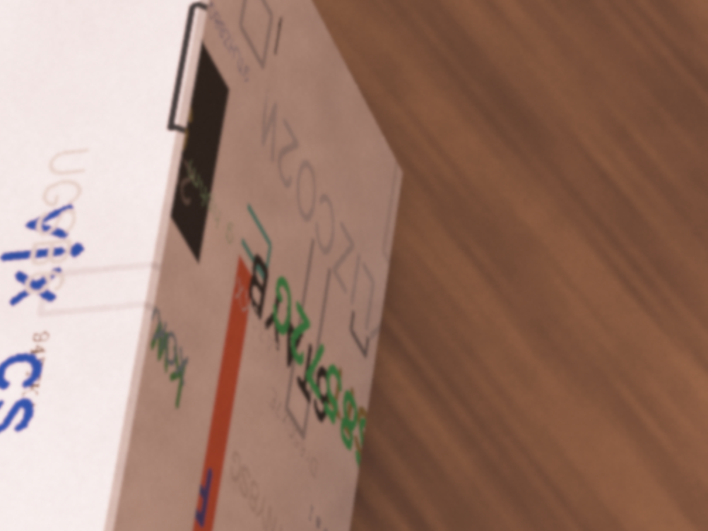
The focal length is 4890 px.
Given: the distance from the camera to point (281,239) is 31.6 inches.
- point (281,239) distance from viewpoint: 31.6 inches
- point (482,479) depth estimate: 32.3 inches
